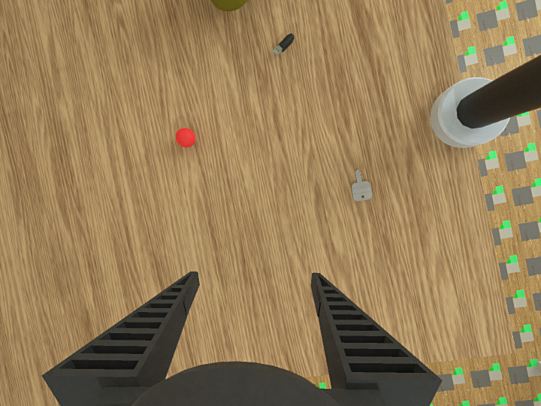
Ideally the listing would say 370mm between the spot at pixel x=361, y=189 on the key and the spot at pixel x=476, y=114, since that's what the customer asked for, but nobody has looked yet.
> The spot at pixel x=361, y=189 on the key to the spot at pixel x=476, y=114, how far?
about 156mm
